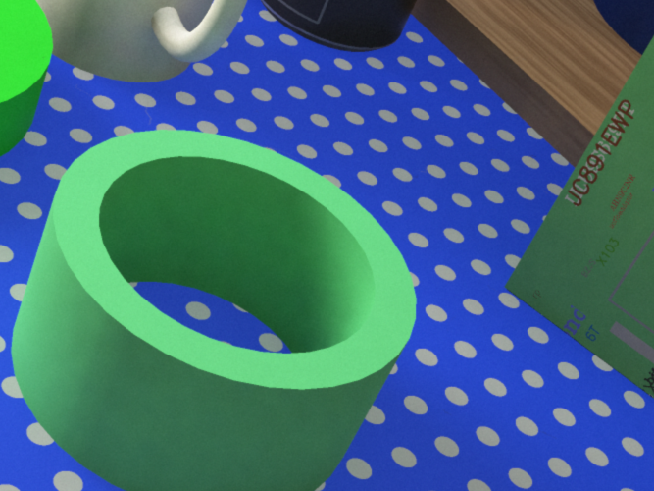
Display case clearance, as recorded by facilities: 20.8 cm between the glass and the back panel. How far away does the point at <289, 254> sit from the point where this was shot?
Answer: 41 cm
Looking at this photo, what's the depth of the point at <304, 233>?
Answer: 40.4 cm
